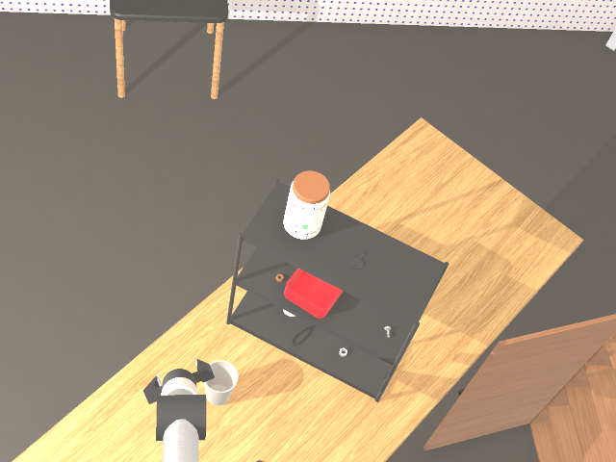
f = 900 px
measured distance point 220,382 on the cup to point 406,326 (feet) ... 1.6
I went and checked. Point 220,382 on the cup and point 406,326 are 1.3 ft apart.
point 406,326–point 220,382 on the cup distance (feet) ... 1.3
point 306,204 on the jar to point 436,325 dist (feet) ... 1.9
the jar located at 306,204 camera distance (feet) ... 5.1
